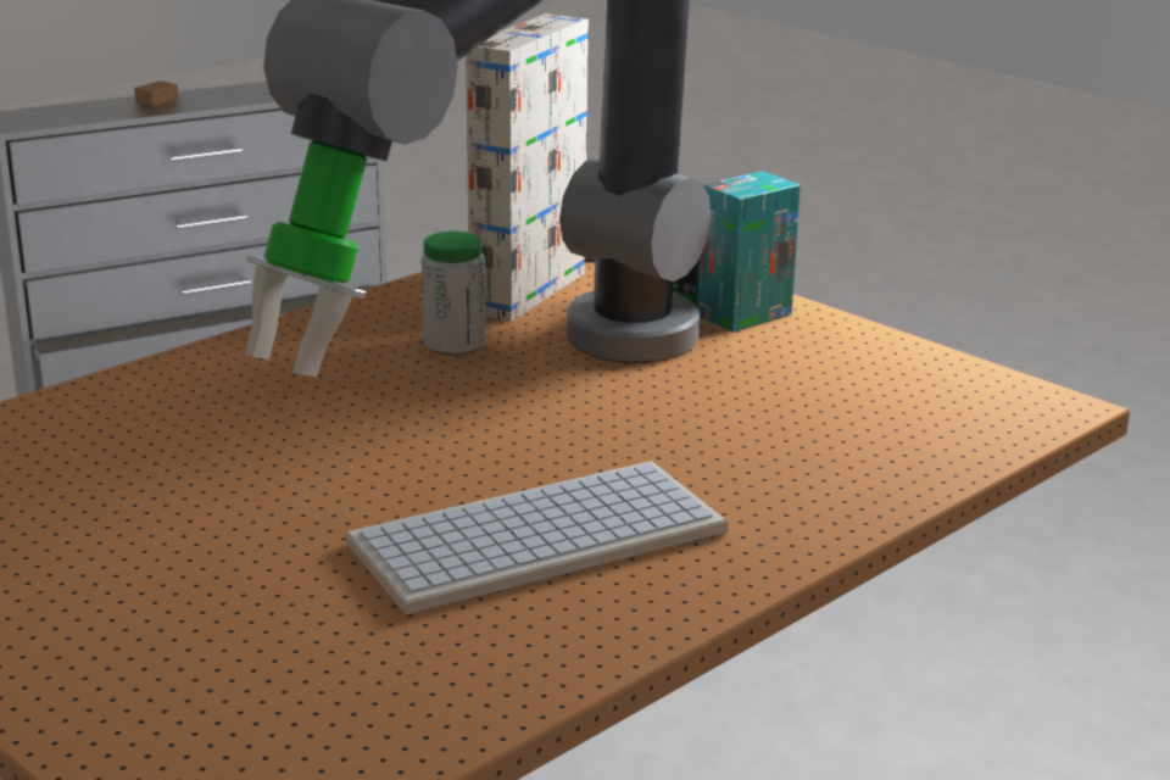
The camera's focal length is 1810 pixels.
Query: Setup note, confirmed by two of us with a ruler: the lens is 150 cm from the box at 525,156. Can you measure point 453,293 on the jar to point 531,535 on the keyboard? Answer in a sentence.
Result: The Euclidean distance from point 453,293 on the jar to point 531,535 on the keyboard measures 33 cm.
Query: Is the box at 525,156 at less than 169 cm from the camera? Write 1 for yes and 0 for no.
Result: 1
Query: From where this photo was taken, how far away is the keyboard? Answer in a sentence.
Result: The camera is separated from the keyboard by 117 cm.
